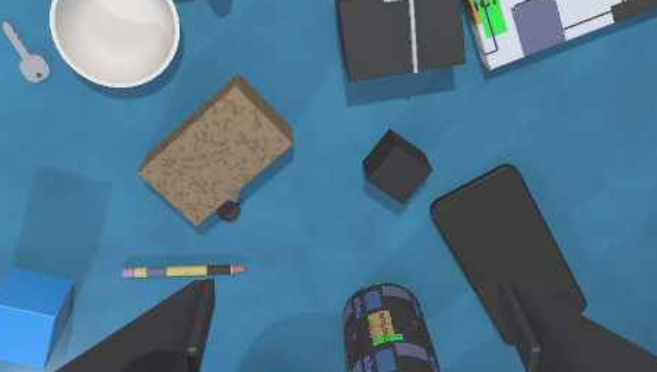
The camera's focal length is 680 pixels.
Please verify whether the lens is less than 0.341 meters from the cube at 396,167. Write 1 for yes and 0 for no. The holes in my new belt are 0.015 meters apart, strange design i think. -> 0
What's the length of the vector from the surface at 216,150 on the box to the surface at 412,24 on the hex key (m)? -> Looks like 0.159 meters.
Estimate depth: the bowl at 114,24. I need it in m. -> About 0.46 meters.
